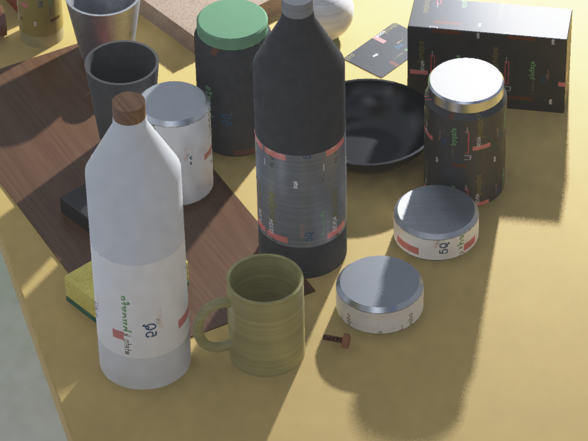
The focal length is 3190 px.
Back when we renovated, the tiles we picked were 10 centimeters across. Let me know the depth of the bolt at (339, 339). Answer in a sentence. I'd estimate 307 centimeters.
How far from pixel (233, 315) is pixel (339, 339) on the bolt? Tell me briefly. 12 centimeters
